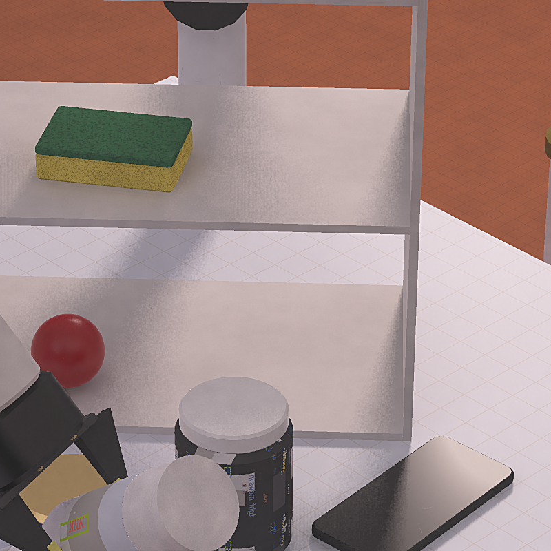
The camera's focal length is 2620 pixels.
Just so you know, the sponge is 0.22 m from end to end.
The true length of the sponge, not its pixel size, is 0.22 m.
